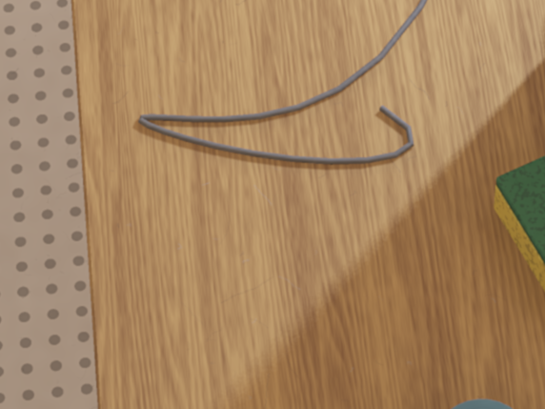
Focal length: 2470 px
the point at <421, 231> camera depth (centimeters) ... 145
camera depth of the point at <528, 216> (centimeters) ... 141
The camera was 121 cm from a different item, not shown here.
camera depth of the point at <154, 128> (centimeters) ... 149
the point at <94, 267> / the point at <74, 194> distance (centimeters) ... 112
